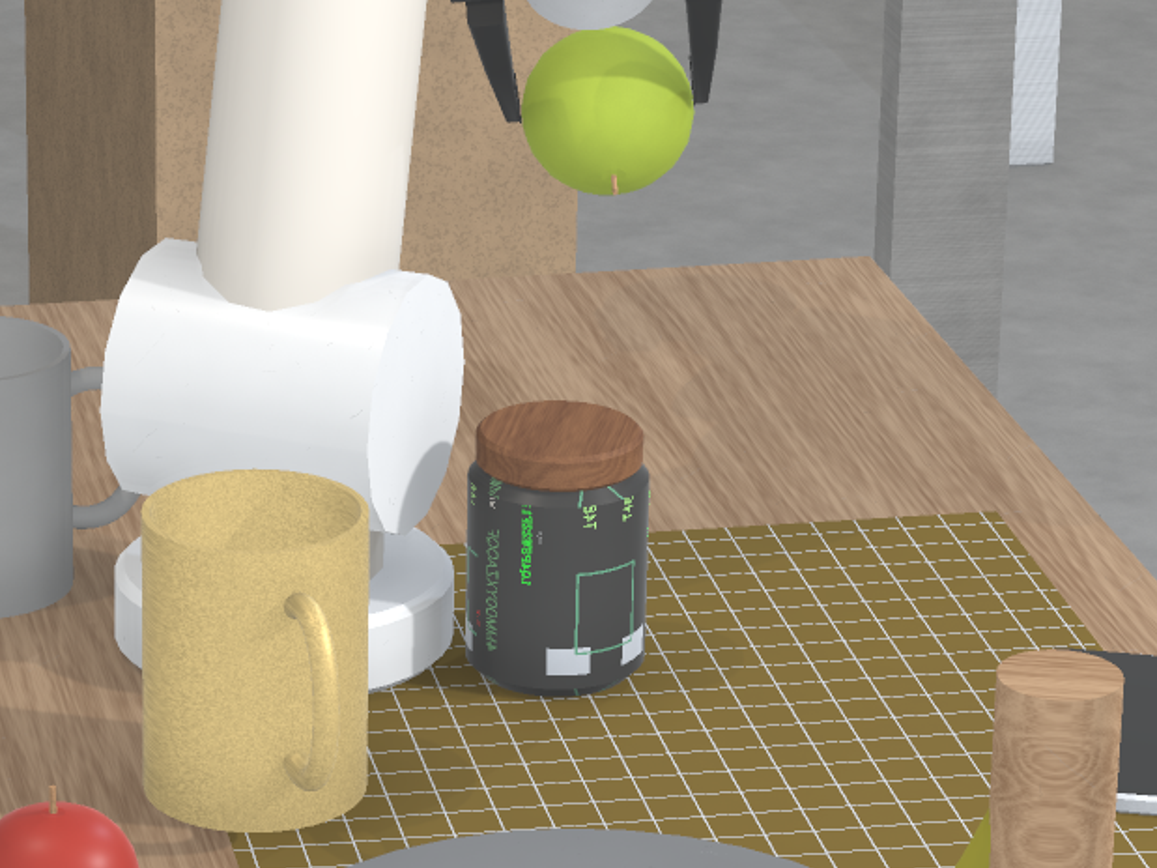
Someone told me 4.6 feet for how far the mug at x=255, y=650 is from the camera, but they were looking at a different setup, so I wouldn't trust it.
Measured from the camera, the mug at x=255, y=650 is 6.2 feet away.
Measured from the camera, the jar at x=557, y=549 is 6.6 feet away.
